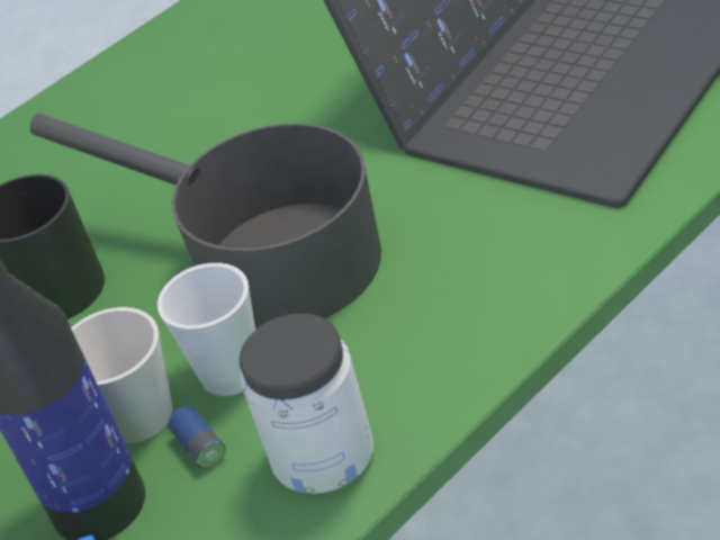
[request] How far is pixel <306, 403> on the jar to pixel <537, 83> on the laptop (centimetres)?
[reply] 51.6 centimetres.
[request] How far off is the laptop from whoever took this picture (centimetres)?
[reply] 133.4 centimetres.
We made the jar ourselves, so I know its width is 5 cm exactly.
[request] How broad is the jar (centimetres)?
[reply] 5 centimetres.
